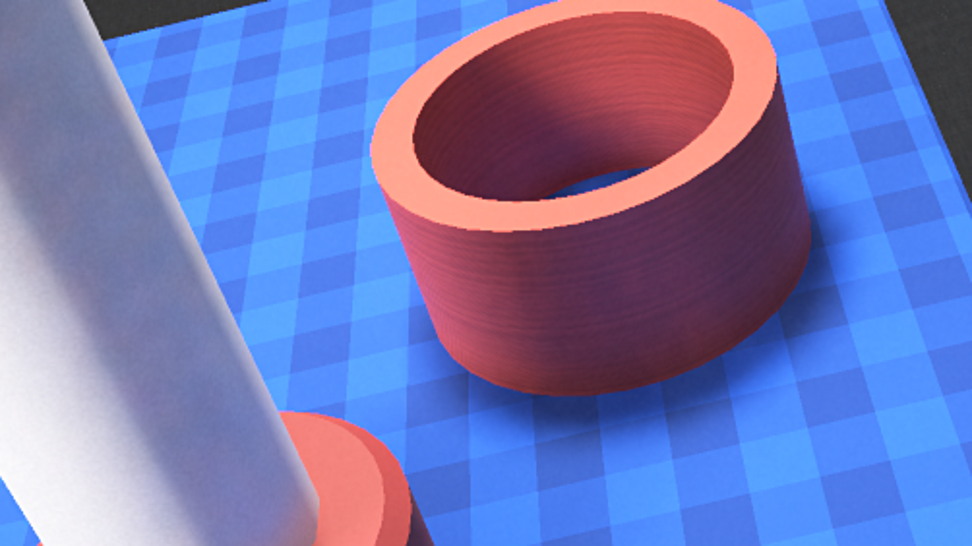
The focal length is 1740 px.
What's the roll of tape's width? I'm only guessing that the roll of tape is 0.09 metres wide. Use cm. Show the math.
Distance: about 39.1 cm
Opposite edges: (409, 257), (791, 130)
Span in the image = sqrt((791 - 409)^2 + (257 - 130)^2) = 403 px
Physical span = distance * span in the image / focal length = 39.1 * 403 / 1740 = 9.1 cm
